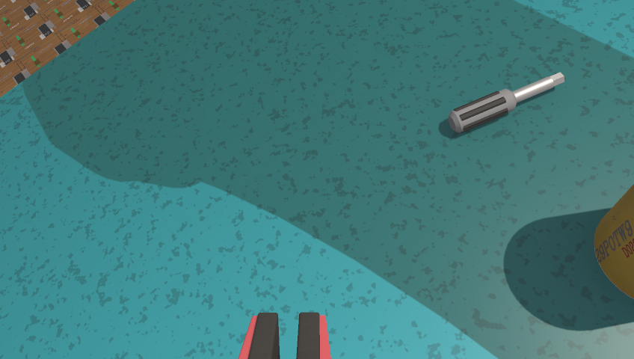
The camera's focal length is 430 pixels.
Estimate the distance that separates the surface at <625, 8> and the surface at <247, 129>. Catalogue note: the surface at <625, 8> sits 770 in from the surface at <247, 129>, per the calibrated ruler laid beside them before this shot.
770 in can't be right. It looks like about 13.9 in.

